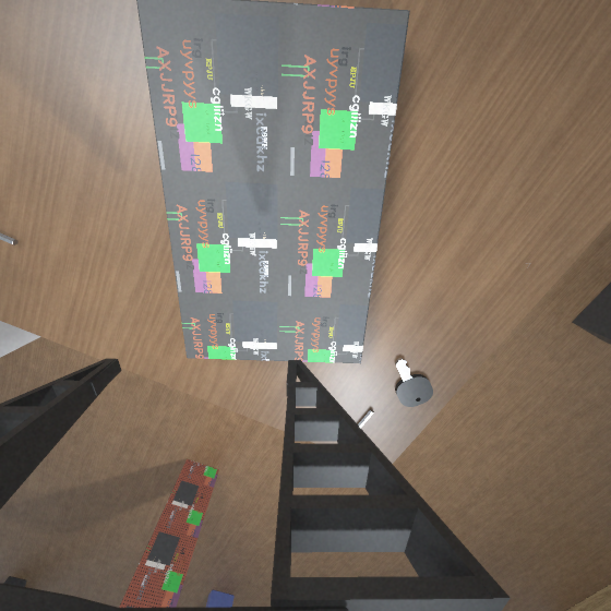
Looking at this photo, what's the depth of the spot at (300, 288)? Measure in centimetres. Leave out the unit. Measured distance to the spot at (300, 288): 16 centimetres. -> 16
